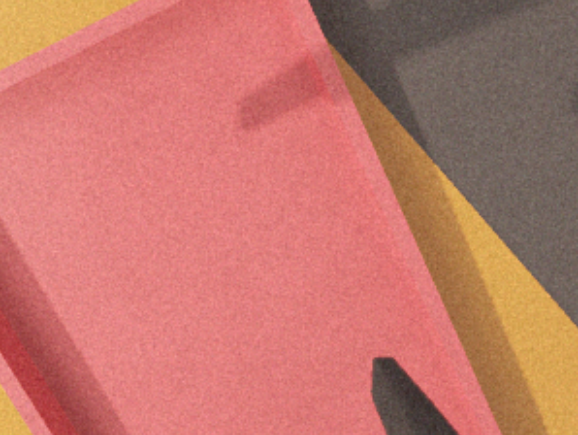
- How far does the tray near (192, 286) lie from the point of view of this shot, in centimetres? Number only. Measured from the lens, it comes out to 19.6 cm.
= 19.6
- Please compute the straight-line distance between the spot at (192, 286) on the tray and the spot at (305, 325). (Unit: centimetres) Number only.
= 3.8
